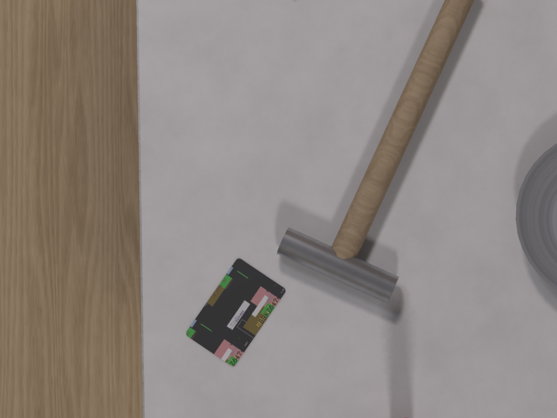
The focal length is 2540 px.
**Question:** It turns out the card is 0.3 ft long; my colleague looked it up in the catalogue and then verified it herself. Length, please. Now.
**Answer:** 0.3 ft

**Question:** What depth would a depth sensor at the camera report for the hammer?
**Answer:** roughly 8.2 ft

